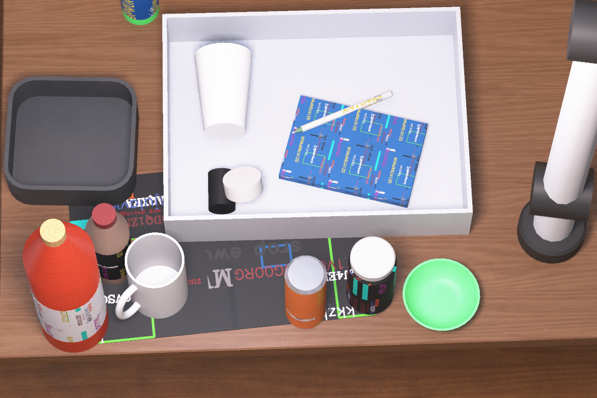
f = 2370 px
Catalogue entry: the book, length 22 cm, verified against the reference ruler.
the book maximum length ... 22 cm
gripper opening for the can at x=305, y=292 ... 6 cm
